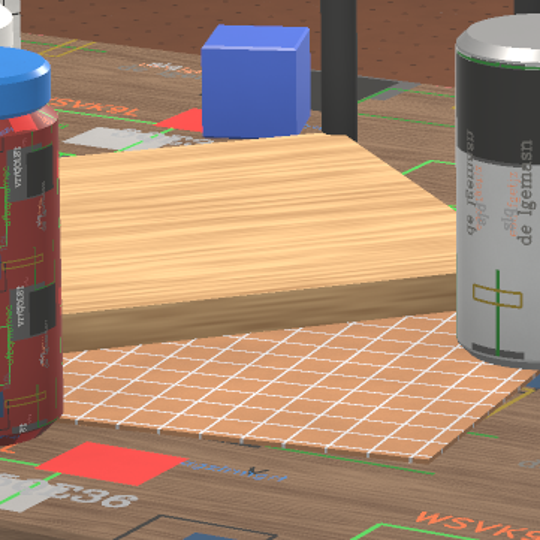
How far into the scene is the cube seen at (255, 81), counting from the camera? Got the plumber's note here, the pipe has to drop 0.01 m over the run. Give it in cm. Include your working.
True size: about 4.6 cm
Endpoints: (202, 82), (308, 82)
Size in the image = 308 - 202 = 106 px
Focal length: about 5410 px
Depth = focal length * true size / size in the image = 5410 * 4.6 / 106 = 234.8 cm
